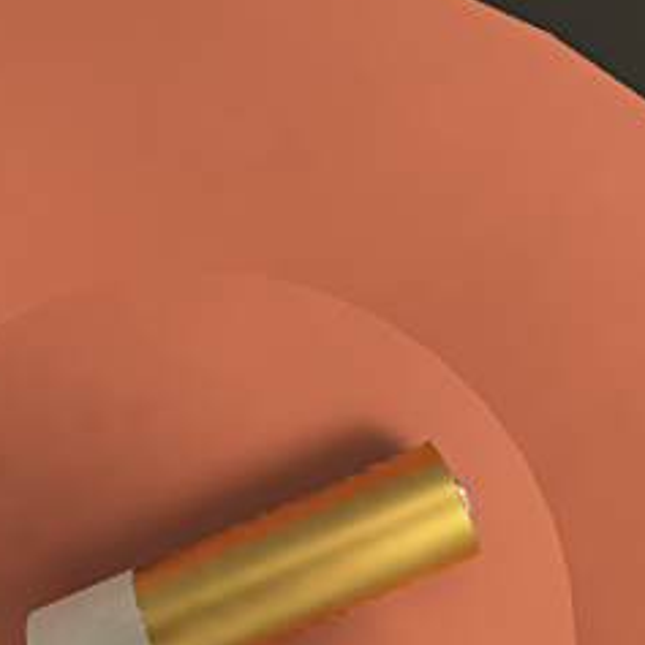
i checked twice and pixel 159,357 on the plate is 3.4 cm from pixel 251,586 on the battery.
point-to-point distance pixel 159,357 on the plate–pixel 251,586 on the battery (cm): 3.4
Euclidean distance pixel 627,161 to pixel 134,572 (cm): 7.8
